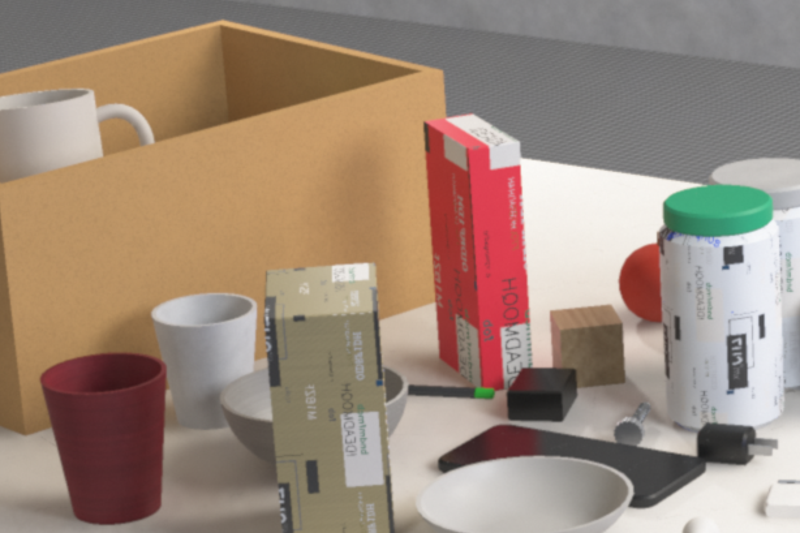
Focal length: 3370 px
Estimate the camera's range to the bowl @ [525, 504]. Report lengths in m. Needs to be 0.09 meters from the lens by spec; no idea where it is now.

It's roughly 2.06 meters from the lens.

